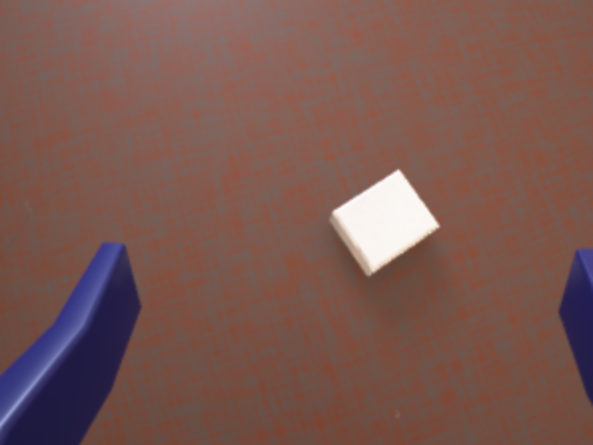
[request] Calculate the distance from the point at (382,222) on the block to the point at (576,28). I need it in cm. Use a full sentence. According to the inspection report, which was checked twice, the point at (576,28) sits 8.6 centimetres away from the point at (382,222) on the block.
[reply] Measured in 3D, the distance from the point at (382,222) on the block to the point at (576,28) is 8.6 centimetres.
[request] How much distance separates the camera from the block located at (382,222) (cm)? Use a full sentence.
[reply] In camera coordinates, the block located at (382,222) has a depth of 14.1 centimetres.
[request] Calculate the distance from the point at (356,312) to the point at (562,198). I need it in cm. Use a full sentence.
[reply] As the crow flies, the point at (356,312) to the point at (562,198) is 6.1 centimetres.
